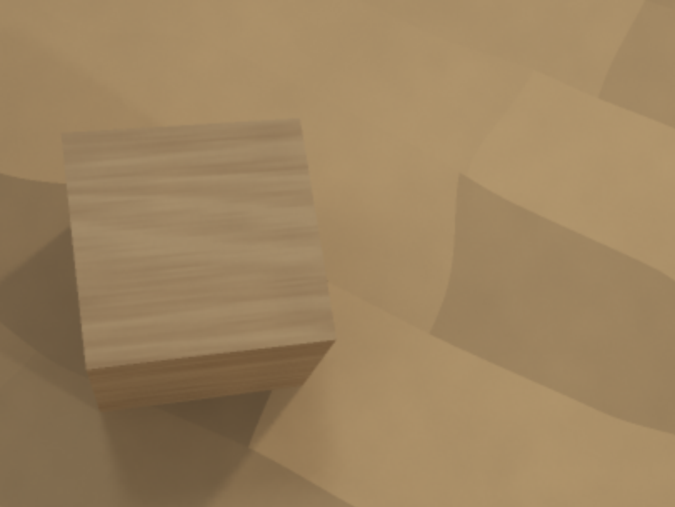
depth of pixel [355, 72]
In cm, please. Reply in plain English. The camera sees pixel [355, 72] at a depth of 26.5 centimetres.
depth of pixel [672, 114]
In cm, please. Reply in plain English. The camera sees pixel [672, 114] at a depth of 28 centimetres.
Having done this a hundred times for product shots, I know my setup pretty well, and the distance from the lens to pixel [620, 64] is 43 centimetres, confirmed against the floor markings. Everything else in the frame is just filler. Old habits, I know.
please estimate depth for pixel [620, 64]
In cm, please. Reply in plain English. The camera is separated from pixel [620, 64] by 43 centimetres.
